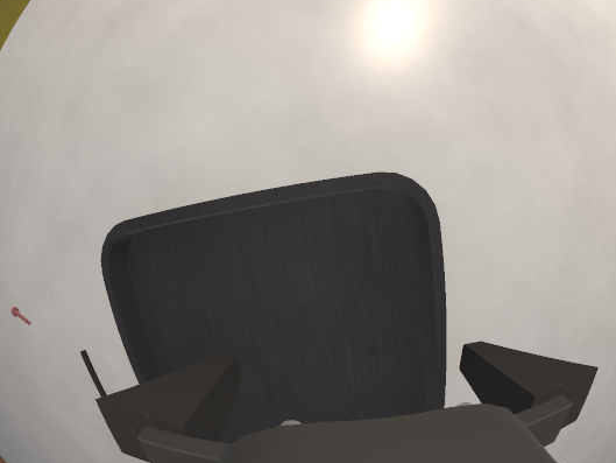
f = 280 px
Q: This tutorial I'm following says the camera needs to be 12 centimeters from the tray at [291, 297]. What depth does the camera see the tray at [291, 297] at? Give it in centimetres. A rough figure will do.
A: 11 centimeters
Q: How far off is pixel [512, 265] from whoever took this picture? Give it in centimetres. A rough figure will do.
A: 10 centimeters
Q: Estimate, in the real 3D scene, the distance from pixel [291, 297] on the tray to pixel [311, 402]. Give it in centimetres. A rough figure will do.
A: 5 centimeters
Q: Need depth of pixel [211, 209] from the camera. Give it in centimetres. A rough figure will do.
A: 9 centimeters
